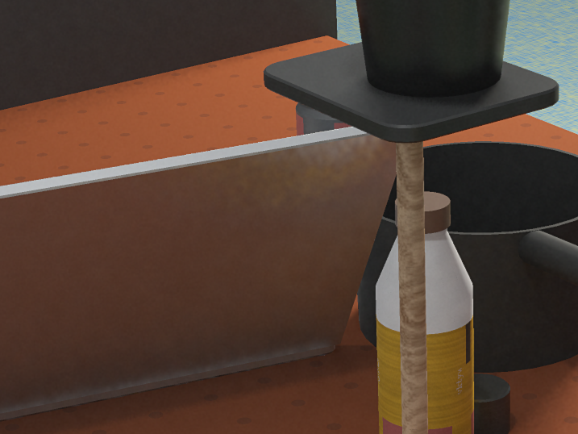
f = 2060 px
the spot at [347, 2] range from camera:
4342 mm
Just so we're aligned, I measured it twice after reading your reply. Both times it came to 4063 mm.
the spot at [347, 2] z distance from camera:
4063 mm
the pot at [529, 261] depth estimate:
1176 mm
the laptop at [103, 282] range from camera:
1105 mm
